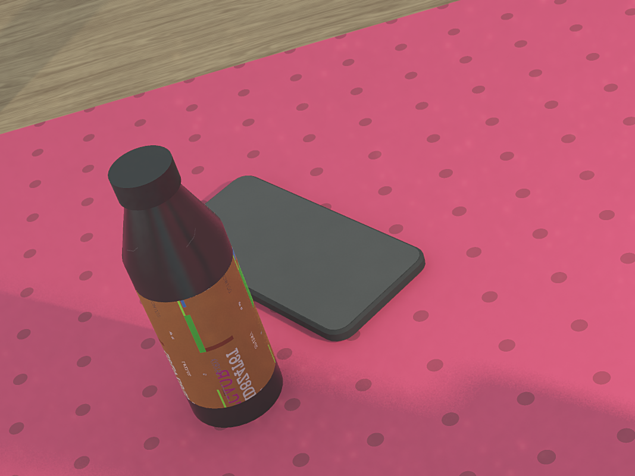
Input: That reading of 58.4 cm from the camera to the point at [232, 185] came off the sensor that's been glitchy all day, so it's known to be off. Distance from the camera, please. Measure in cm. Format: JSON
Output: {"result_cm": 78.4}
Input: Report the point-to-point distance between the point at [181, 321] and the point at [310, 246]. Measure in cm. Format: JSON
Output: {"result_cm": 14.3}
